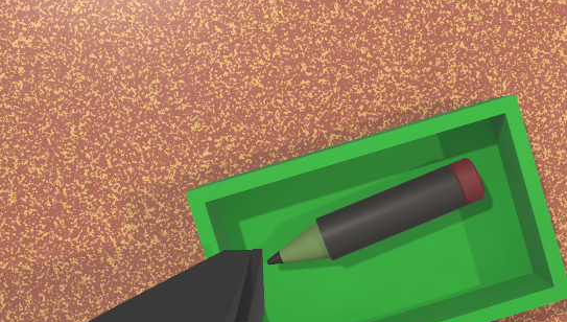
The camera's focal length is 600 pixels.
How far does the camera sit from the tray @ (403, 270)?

about 9.8 in

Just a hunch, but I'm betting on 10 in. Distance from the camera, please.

about 9.8 in

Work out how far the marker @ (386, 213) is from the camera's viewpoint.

about 9.1 in

